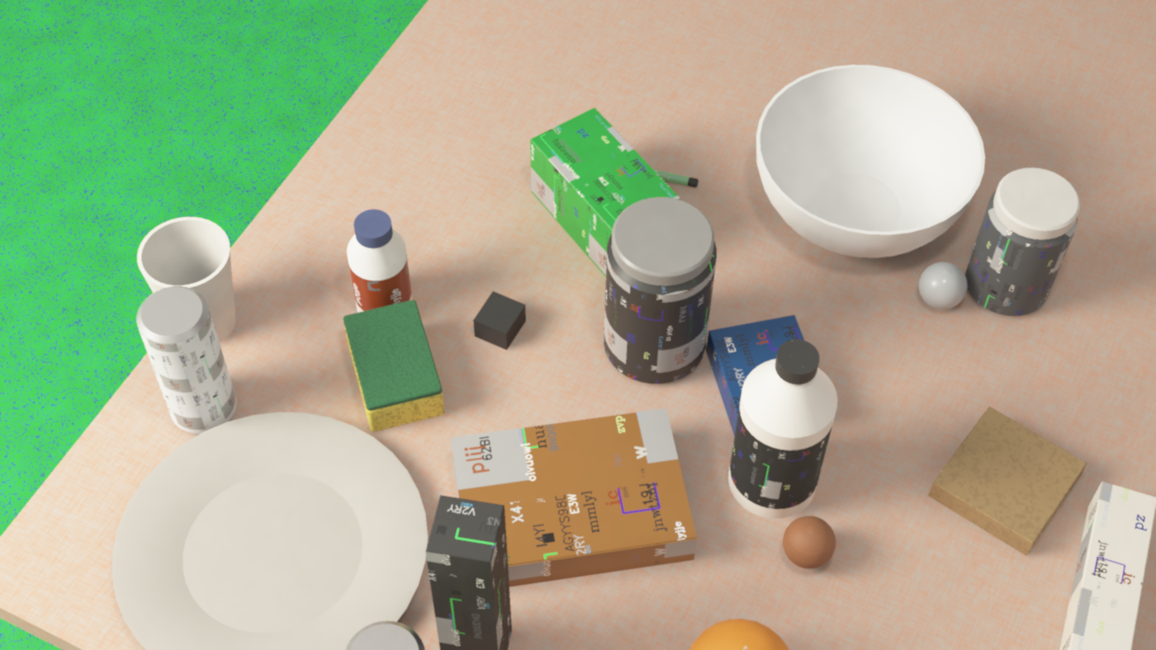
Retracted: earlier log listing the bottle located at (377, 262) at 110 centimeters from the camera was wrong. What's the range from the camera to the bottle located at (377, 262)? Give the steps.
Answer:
Physical size ≈ 4.7 cm
Endpoints: (348, 263), (406, 253)
Apparent size = √((406 - 348)² + (263 - 253)²) = 59 px
Focal length ≈ 1610 px
Depth = focal length · physical size / apparent size = 1610 · 4.7 / 59 = 128.3 cm
